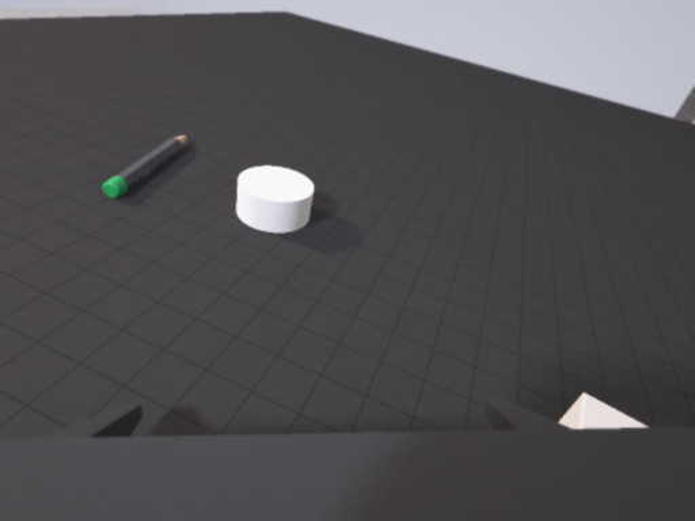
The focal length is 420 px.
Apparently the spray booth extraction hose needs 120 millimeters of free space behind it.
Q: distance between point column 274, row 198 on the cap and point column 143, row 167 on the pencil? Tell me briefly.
Close to 94 millimeters.

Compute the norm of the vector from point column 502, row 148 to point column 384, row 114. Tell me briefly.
About 141 millimeters, straight-line.

